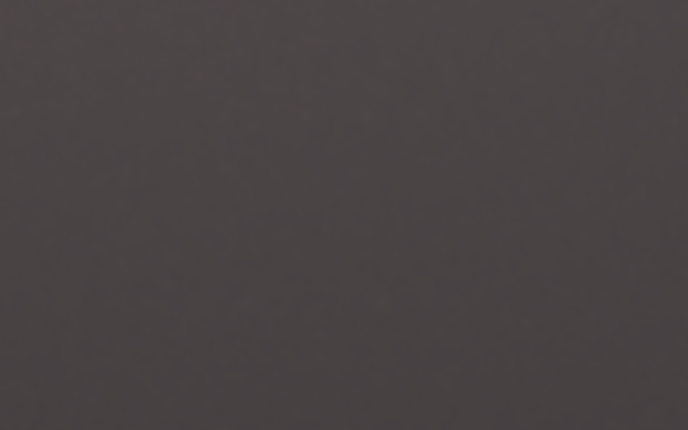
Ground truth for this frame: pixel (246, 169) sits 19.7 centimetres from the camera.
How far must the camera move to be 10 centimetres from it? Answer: 9.7 centimetres
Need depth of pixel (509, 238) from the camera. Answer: 20.2 centimetres
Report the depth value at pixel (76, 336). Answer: 20.1 centimetres
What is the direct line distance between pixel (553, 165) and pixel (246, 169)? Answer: 2.4 centimetres
